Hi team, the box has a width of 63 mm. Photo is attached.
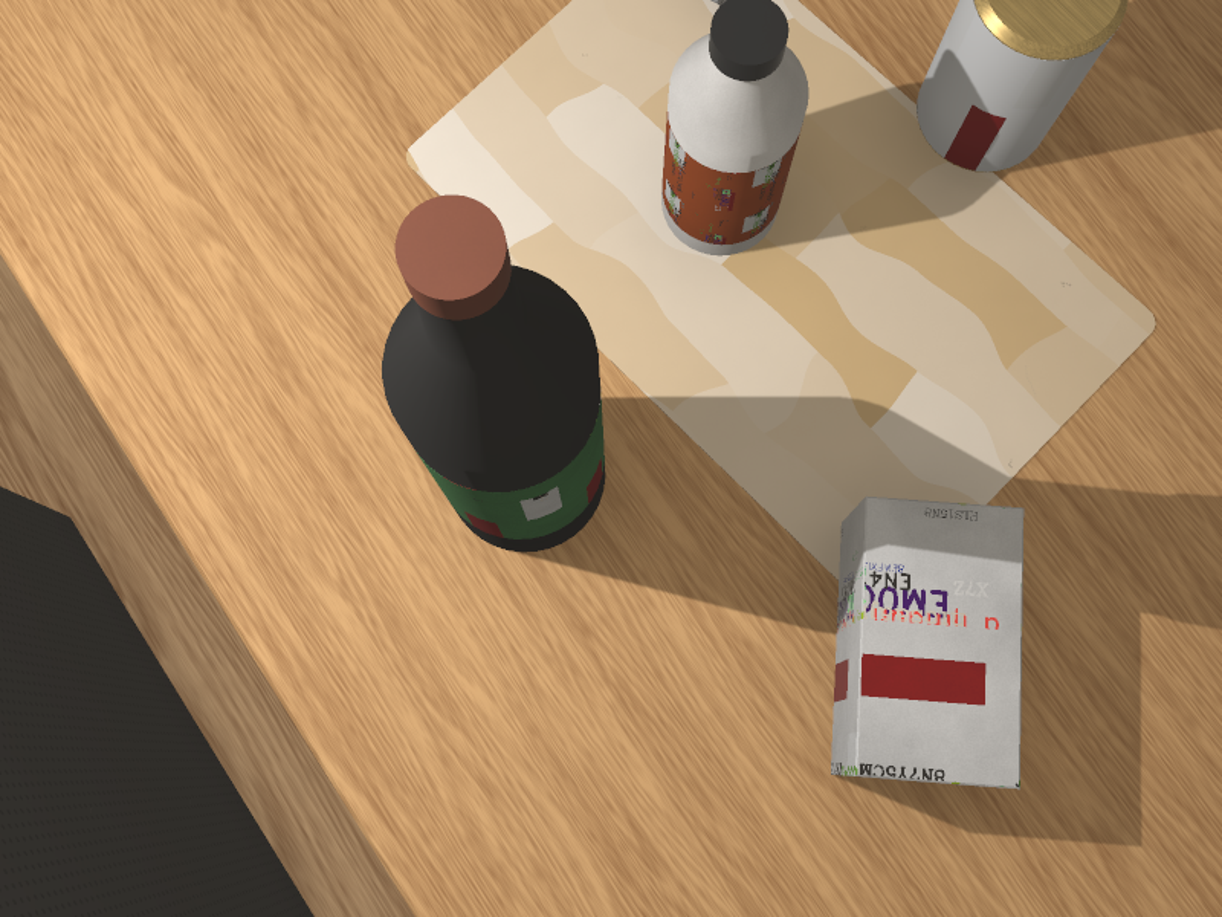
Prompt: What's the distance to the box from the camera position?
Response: 448 mm.

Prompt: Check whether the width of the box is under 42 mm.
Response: No.

